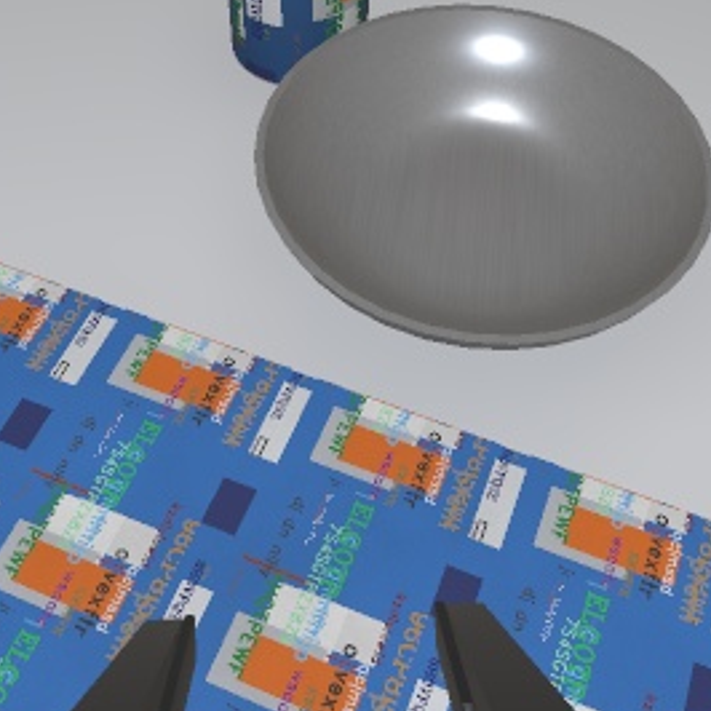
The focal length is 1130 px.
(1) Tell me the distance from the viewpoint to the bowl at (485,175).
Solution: Along the camera's viewing axis, the bowl at (485,175) is 39.4 centimetres out.
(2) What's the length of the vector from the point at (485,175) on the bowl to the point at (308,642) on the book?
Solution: The distance from the point at (485,175) on the bowl to the point at (308,642) on the book is 18.4 centimetres.
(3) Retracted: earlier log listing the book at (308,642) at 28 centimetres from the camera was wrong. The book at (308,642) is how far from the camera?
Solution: The z-distance from the camera to the book at (308,642) is 27.7 centimetres.
